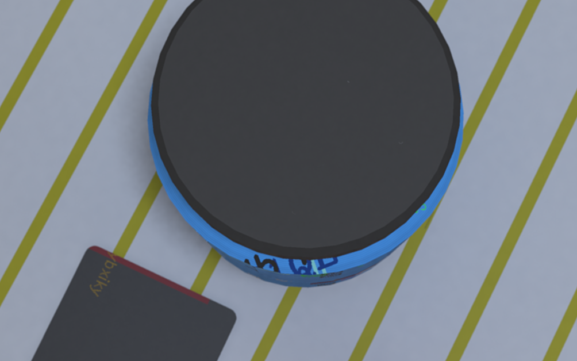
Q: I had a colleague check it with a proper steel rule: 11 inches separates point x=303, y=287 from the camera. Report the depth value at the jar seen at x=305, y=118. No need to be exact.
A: about 8 inches
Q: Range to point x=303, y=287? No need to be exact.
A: 11 inches
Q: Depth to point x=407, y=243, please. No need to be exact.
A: about 11 inches
